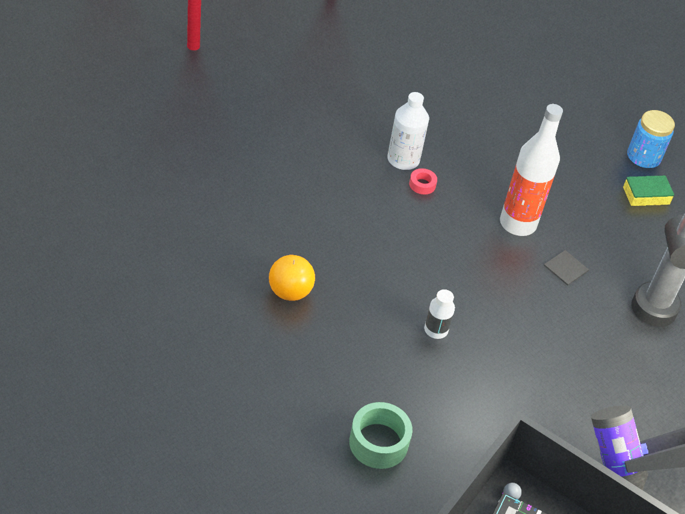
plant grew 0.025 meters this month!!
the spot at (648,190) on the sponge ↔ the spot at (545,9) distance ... 0.64 meters.
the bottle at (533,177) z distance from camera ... 2.27 meters.
